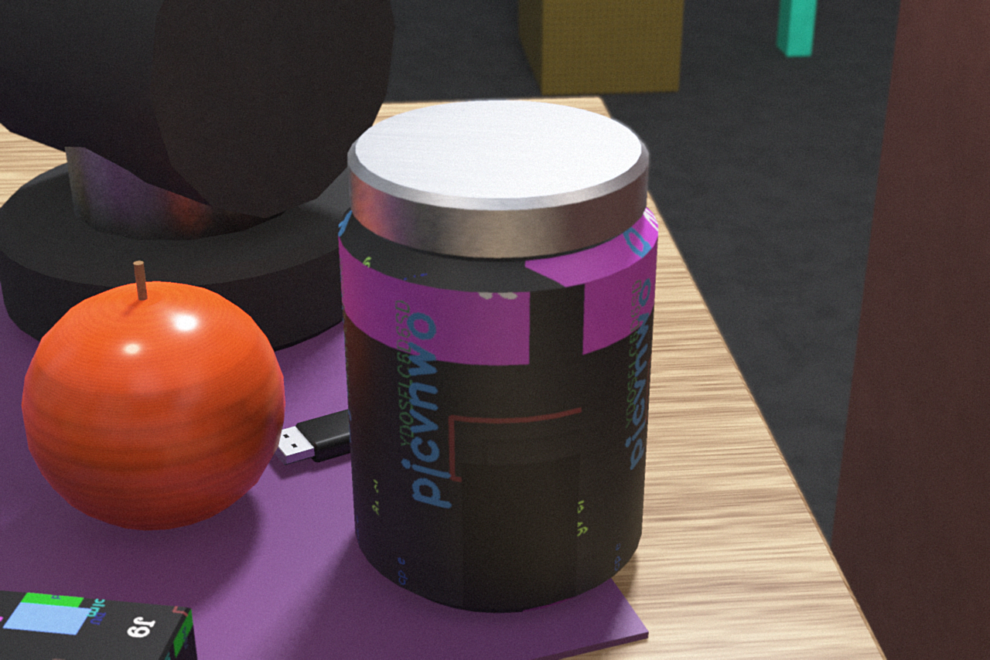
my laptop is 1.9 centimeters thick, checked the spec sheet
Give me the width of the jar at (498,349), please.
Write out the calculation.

Distance: about 34.1 cm
Edge pixels: (345, 357), (651, 357)
Size in the image = 651 - 345 = 306 px
Focal length: about 1430 px
Real size = distance * size in the image / focal length = 34.1 * 306 / 1430 = 7.3 cm
